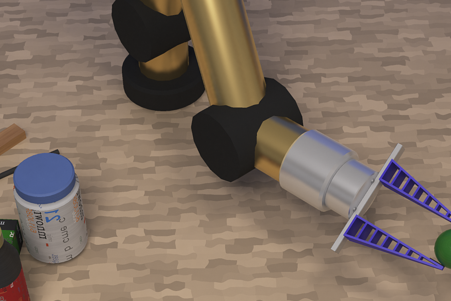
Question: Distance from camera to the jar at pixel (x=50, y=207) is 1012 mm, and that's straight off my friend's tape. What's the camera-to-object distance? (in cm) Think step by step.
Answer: Depth = 101.2 cm (as stated)
There's nothing to calculate: the depth is 101.2 cm.
